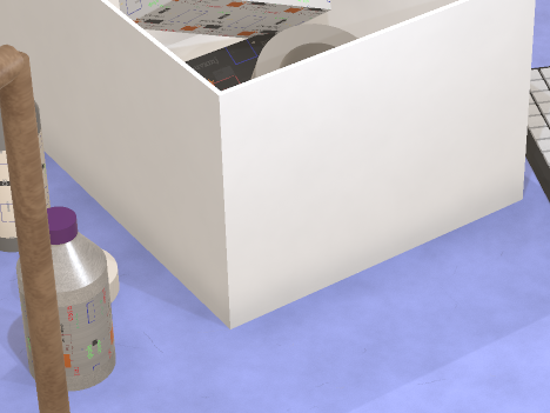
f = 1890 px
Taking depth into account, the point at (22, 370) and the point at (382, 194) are 0.32 m apart.
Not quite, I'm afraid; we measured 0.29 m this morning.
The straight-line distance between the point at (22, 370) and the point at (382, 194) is 0.29 m.
